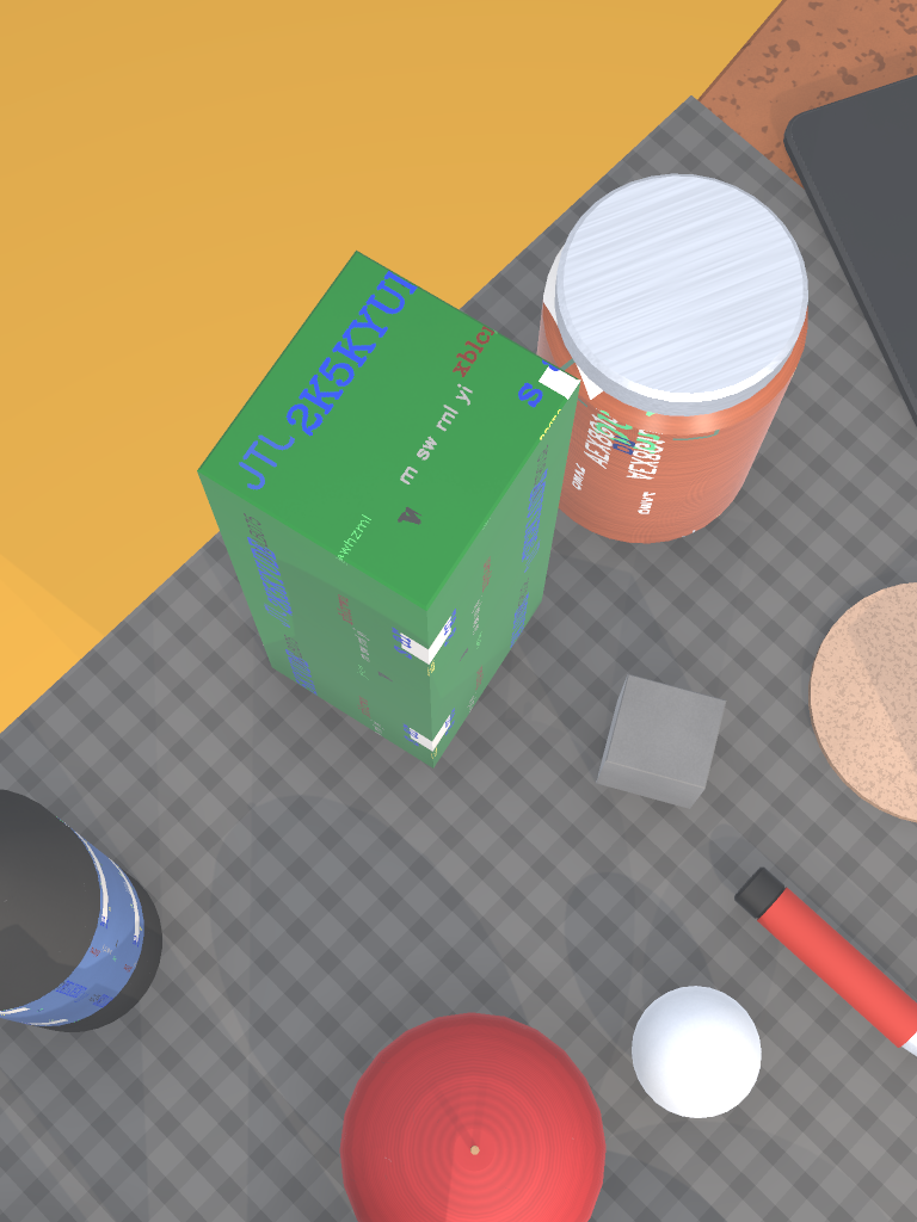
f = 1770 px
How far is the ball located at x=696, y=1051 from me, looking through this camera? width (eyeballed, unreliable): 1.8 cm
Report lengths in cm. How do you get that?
Real size: about 4.2 cm
Endpoints: (649, 1005), (742, 1098)
Size in the image = sqrt((742 - 649)^2 + (1098 - 1005)^2) = 132 px
Depth = focal length * real size / size in the image = 1770 * 4.2 / 132 = 56.3 cm
